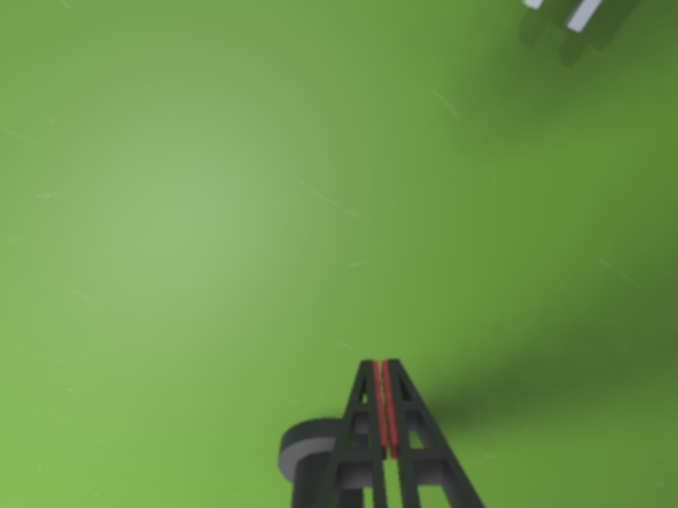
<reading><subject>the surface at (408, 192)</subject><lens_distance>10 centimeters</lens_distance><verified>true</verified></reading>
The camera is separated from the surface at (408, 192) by 10 centimeters.
